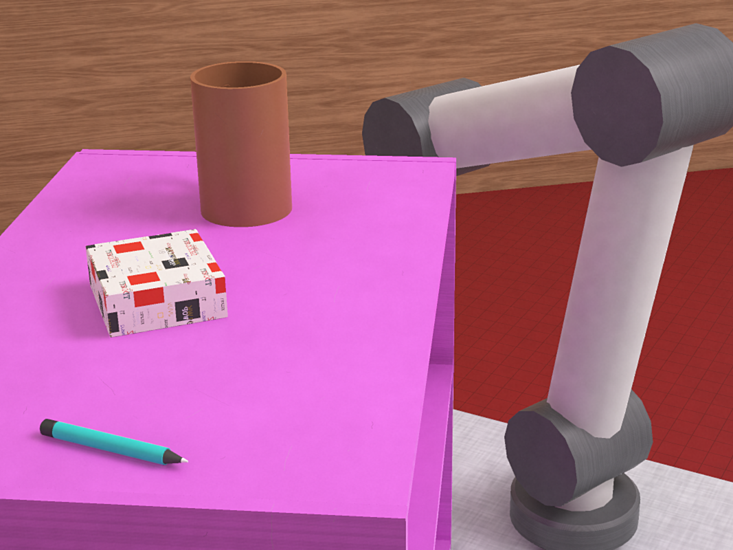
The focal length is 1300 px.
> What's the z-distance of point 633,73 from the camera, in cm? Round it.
Roughly 99 cm.
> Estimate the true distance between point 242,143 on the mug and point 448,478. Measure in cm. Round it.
Roughly 43 cm.
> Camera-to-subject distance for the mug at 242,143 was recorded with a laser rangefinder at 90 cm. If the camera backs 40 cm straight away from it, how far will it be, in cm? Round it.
130 cm.
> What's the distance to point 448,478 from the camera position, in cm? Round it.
Roughly 117 cm.
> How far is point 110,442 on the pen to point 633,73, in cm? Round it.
Roughly 50 cm.
